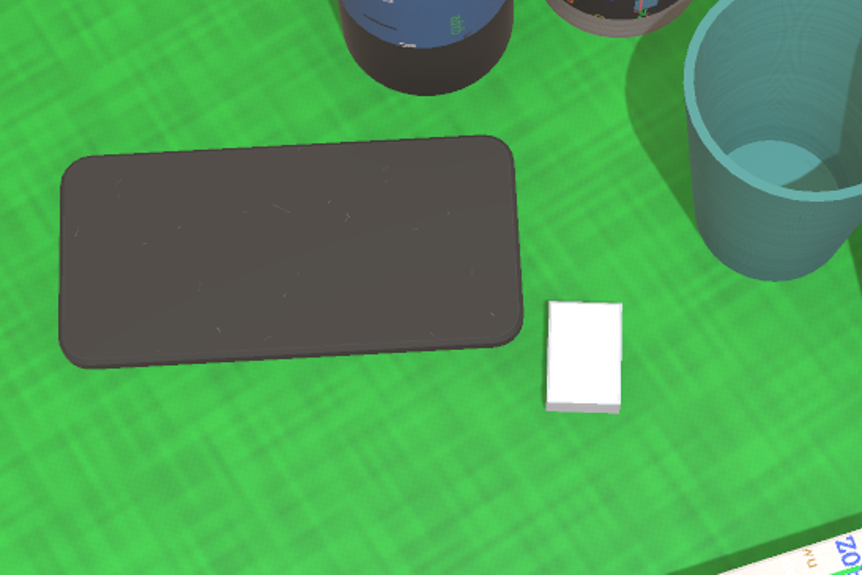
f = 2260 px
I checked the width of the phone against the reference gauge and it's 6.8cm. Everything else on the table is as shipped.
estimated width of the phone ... 6.8cm
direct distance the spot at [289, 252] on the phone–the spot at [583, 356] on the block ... 9.6cm
